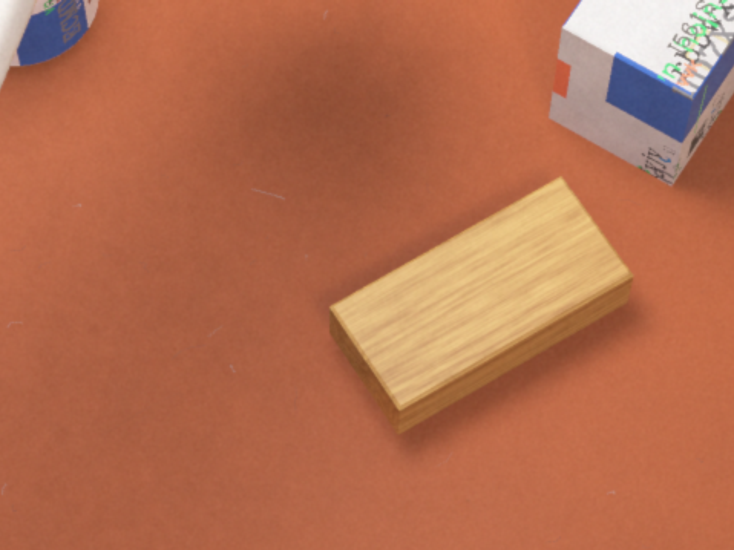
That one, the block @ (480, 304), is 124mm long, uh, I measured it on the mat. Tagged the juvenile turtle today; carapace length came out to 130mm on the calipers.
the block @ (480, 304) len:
124mm
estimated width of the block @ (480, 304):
62mm
